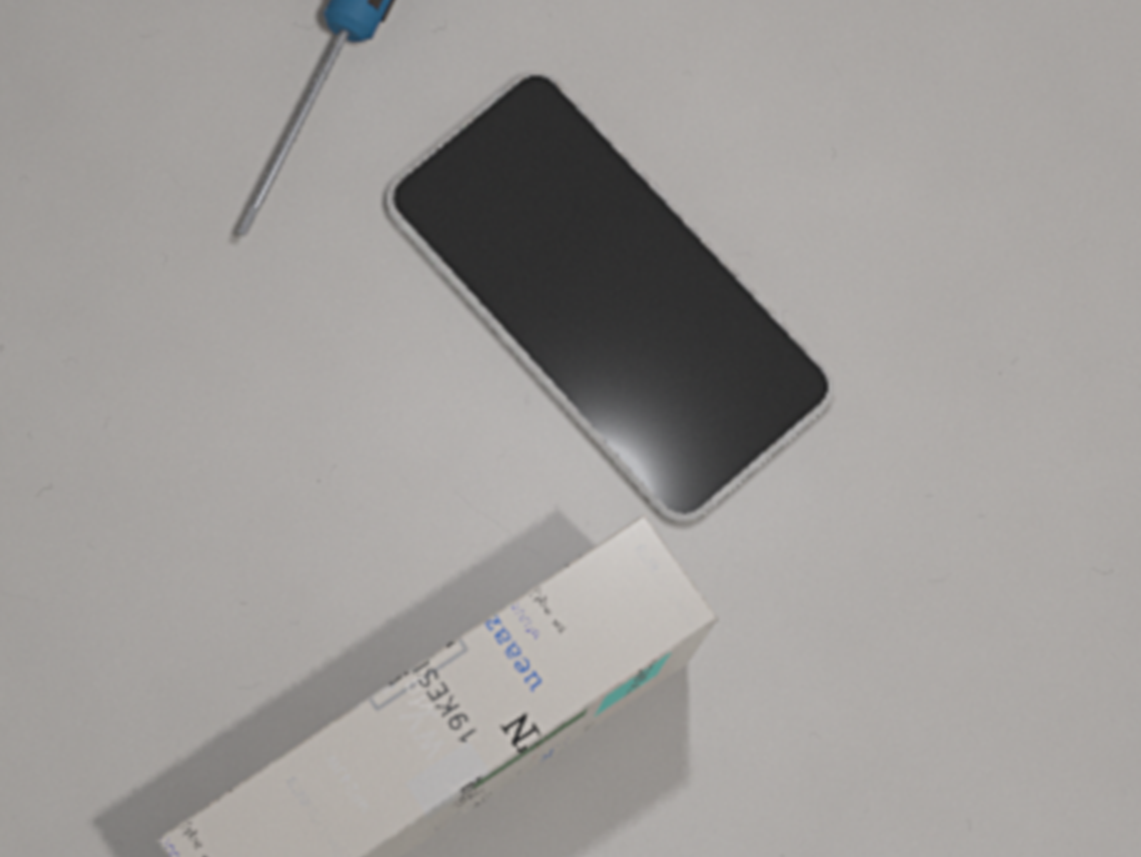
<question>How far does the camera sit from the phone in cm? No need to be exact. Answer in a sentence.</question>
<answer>The camera sees the phone at a depth of 102 centimetres.</answer>
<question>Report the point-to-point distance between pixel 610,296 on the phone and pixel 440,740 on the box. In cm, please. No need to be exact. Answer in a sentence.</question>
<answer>Measured in 3D, the distance from pixel 610,296 on the phone to pixel 440,740 on the box is 19 centimetres.</answer>
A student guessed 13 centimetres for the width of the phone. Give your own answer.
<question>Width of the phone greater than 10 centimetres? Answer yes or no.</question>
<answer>no</answer>
